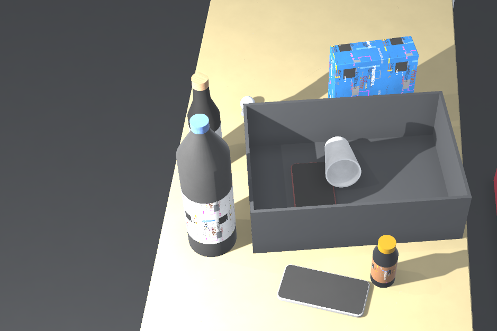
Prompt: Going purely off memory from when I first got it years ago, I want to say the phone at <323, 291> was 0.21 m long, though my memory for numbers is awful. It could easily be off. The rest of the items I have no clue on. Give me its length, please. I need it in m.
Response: Roughly 0.15 m.

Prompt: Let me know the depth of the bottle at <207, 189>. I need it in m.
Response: The camera is 1.48 m from the bottle at <207, 189>.

